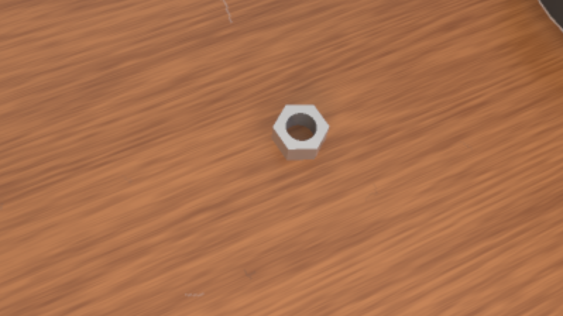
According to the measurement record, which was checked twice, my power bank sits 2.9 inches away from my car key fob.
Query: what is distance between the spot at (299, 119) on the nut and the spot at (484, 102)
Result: 2.7 inches
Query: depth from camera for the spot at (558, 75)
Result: 9.3 inches
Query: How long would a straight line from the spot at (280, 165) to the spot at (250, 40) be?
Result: 2 inches
